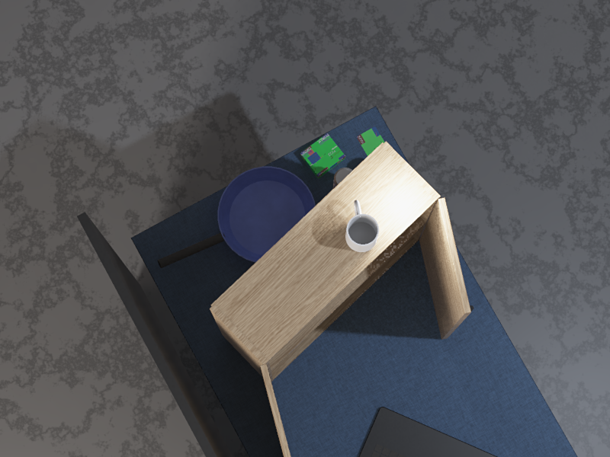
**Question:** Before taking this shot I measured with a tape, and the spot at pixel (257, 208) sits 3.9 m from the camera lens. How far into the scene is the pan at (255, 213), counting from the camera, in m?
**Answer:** 3.9

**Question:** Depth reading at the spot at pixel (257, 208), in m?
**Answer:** 3.9

